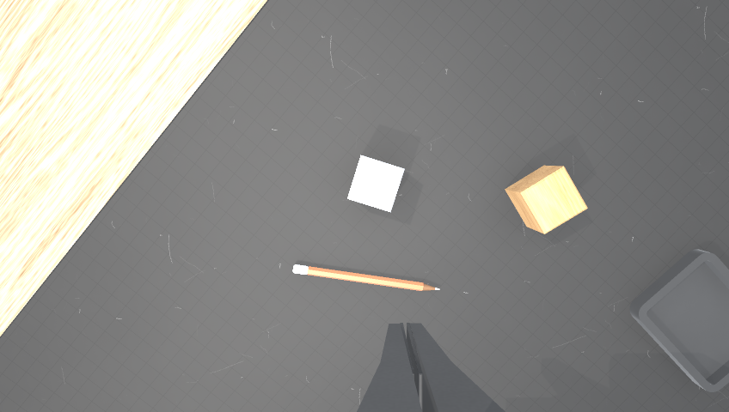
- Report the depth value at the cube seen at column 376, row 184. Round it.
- 0.31 meters.
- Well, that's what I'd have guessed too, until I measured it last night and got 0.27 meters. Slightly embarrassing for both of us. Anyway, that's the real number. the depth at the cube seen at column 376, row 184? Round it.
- The answer is 0.27 meters.
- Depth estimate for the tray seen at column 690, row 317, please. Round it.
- 0.31 meters from the camera.
